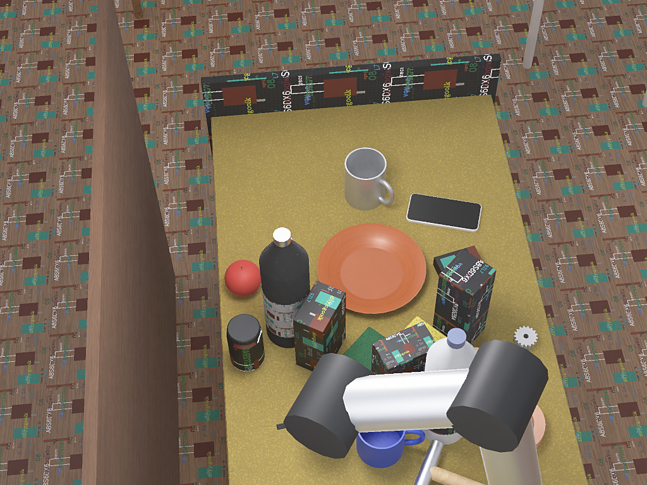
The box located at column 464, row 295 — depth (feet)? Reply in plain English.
It's about 6.4 ft away.
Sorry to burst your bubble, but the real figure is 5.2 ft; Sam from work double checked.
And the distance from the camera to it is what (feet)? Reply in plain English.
5.2 ft from the camera.
